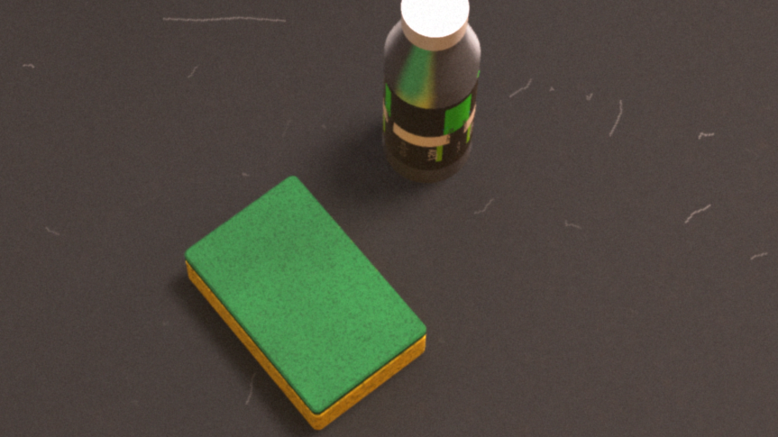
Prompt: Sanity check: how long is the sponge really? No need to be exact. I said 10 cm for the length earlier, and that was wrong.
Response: about 11 cm

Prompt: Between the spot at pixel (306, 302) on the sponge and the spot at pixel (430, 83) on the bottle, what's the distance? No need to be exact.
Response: about 12 cm

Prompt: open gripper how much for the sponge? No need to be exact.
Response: about 7 cm

